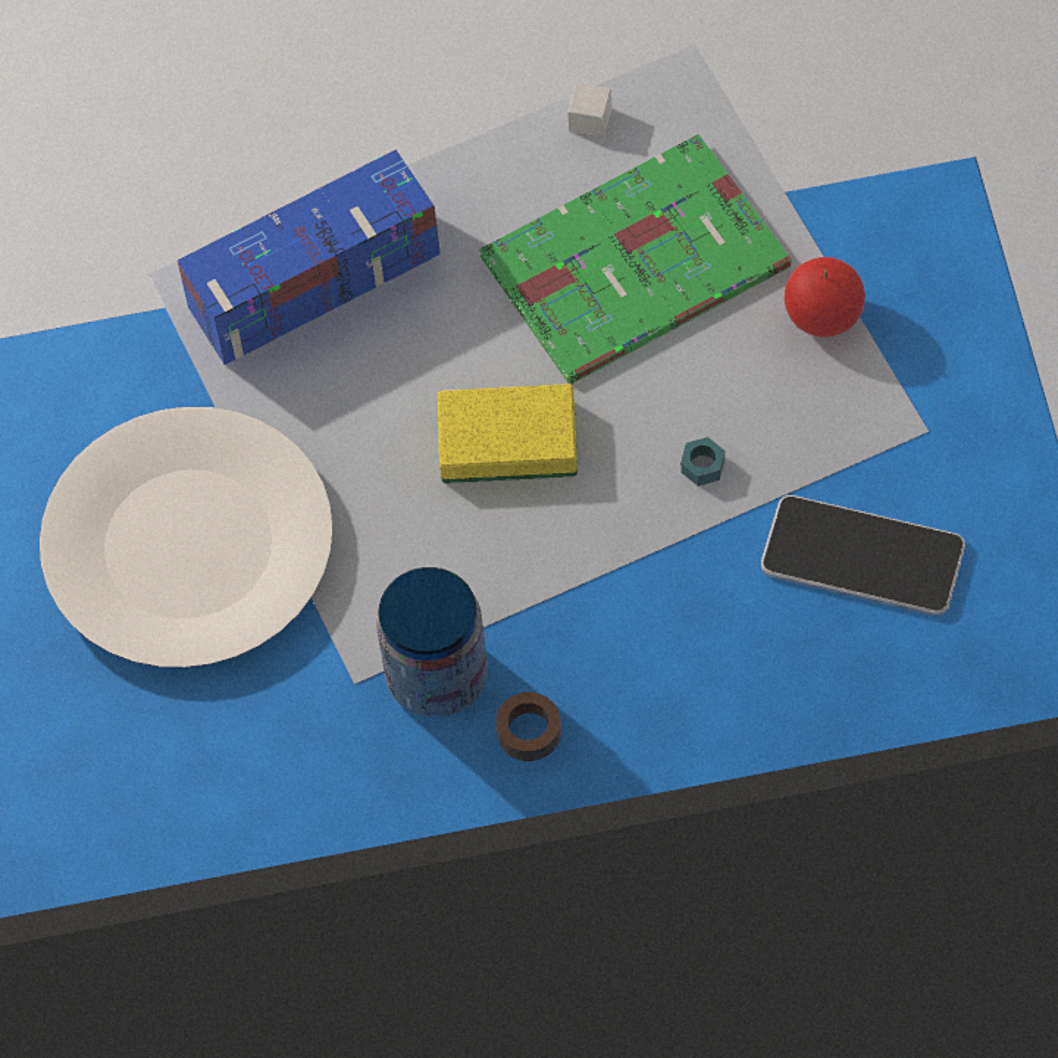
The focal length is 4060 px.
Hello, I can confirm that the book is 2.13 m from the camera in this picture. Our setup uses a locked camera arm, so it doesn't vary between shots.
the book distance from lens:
2.13 m
